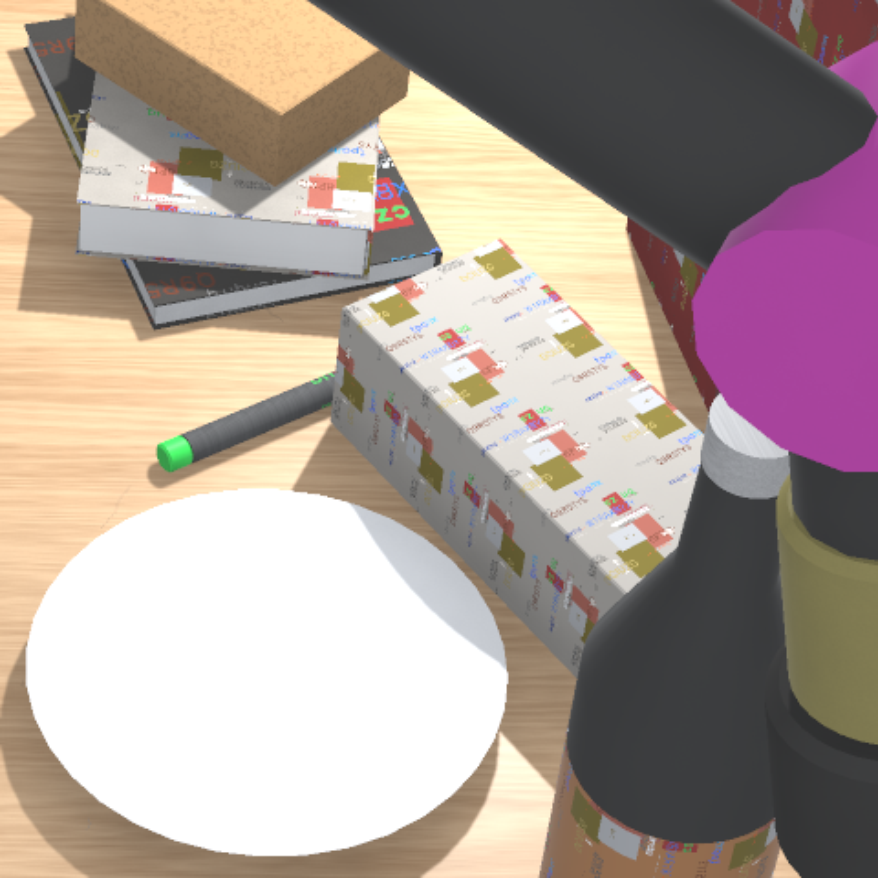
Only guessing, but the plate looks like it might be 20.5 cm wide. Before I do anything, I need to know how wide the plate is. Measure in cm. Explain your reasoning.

Depth ≈ 124.0 cm
Endpoints: (26, 673), (505, 673)
Size in pixels = 505 - 26 = 479 px
Focal length ≈ 3360 px
True size = depth × size in pixels / focal length = 124.0 × 479 / 3360 = 17.7 cm
